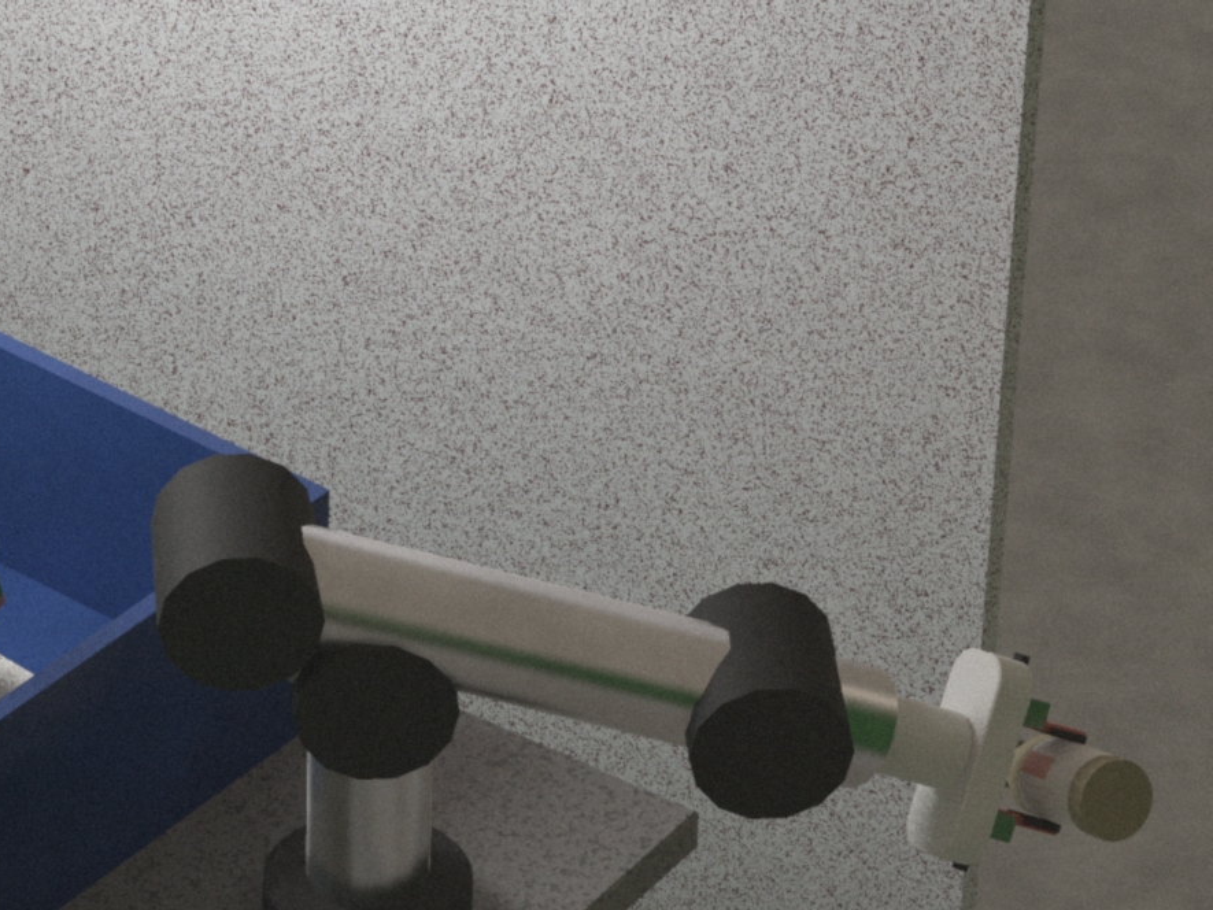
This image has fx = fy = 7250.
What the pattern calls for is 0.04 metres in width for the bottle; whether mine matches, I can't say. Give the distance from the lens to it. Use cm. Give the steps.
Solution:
Real span ≈ 4.8 cm
Endpoints: (1066, 825), (1094, 748)
Span in pixels = sqrt((1094 - 1066)^2 + (825 - 748)^2) = 82 px
Depth = focal length * real span / span in pixels = 7250 * 4.8 / 82 = 424.4 cm
